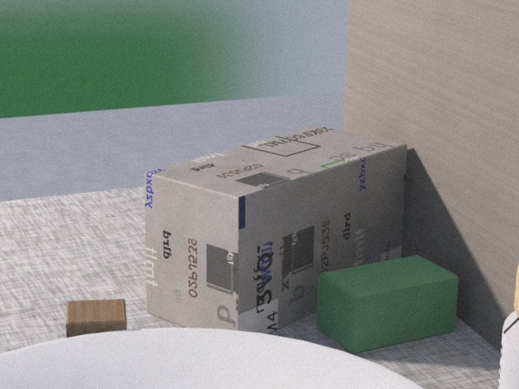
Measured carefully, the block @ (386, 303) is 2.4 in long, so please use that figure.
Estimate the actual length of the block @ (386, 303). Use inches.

2.4 in

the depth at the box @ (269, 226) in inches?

19.3 in

